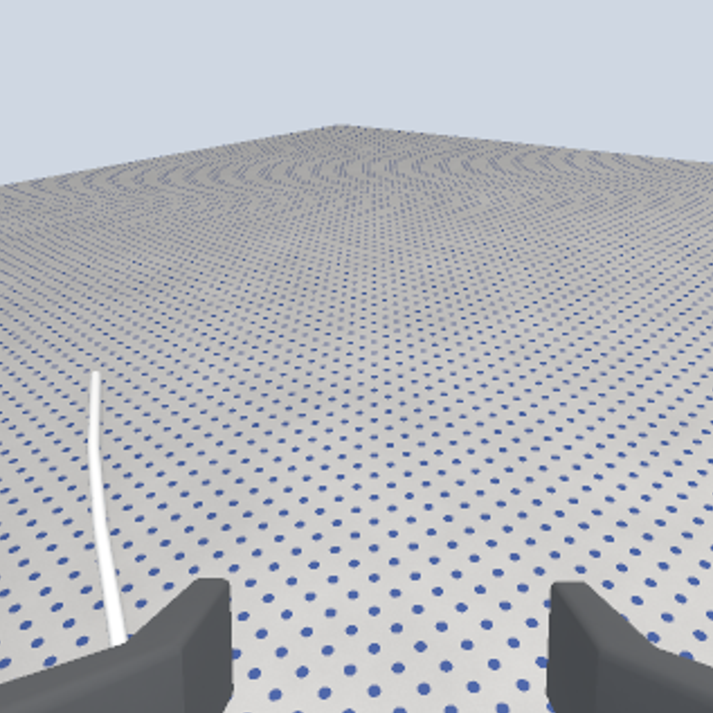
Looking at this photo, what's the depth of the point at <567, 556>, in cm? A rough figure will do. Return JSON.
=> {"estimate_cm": 19}
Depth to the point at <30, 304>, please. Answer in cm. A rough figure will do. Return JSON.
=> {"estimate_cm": 43}
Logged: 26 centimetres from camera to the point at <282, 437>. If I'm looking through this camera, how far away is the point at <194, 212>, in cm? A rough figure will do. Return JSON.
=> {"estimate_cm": 62}
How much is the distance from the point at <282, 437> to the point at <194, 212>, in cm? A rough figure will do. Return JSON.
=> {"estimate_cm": 42}
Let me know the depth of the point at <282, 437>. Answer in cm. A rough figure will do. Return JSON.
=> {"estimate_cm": 26}
